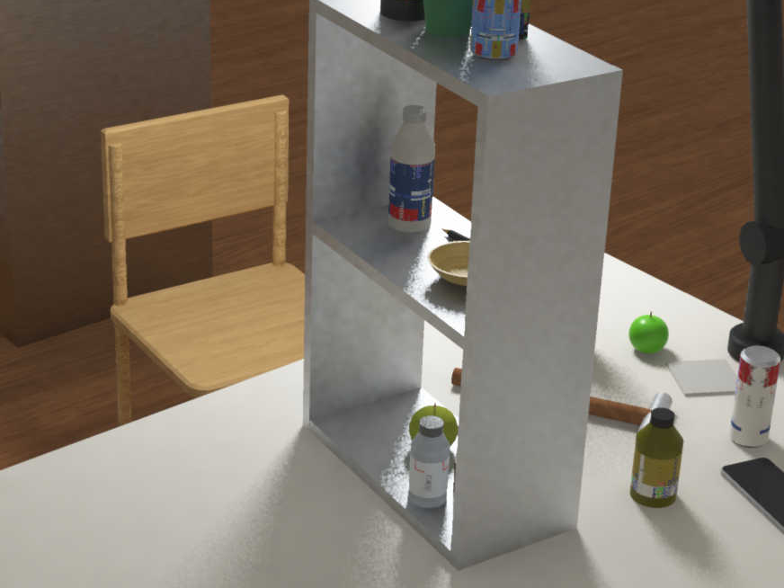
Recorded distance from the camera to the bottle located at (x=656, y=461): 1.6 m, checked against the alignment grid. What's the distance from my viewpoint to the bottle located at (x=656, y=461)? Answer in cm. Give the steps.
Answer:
Distance = 160.0 cm (as stated)
So the depth is 160.0 cm.
